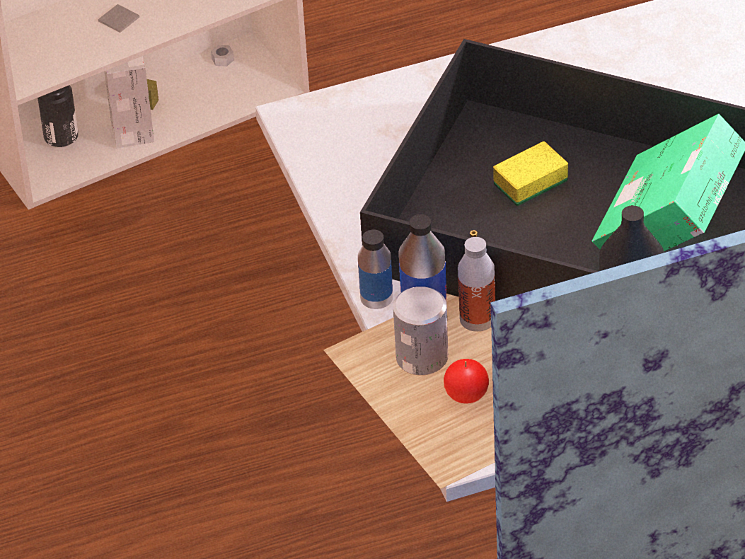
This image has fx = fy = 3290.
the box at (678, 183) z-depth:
15.2 ft
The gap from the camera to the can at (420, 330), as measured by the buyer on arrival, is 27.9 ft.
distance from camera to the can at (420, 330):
27.9 ft
